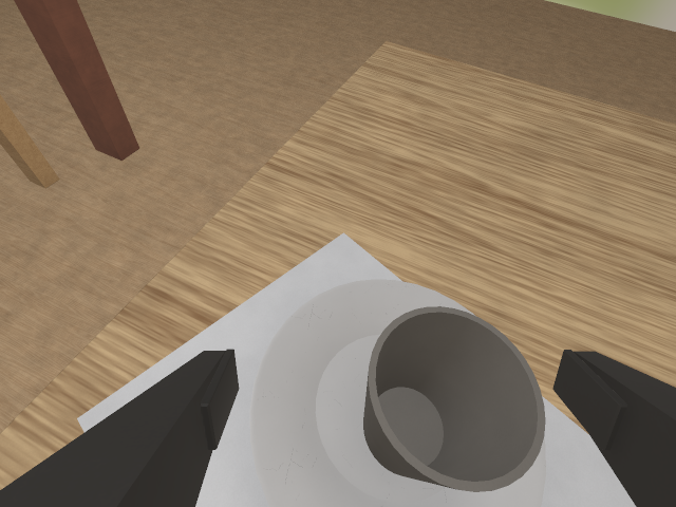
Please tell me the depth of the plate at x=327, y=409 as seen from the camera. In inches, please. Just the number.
8.1

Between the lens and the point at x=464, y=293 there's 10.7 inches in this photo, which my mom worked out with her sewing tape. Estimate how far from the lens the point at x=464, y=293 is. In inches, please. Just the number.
10.7

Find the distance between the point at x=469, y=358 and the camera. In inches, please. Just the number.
6.8

